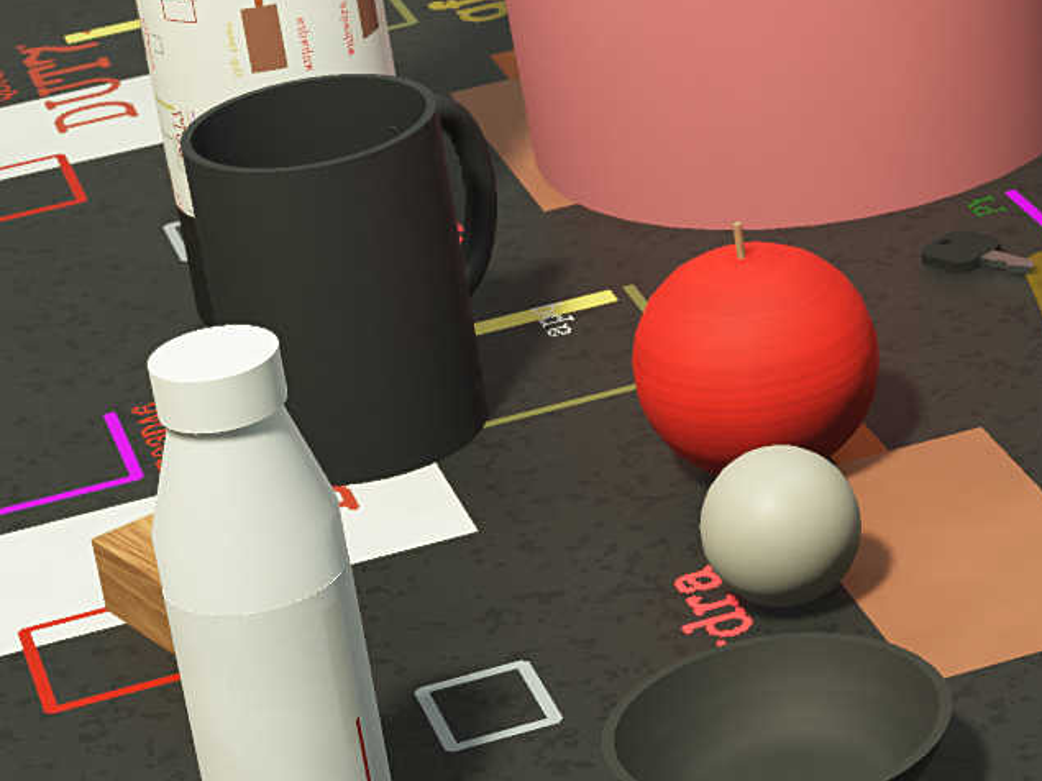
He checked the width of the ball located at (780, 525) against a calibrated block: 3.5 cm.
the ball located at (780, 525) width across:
3.5 cm
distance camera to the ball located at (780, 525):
87.1 cm
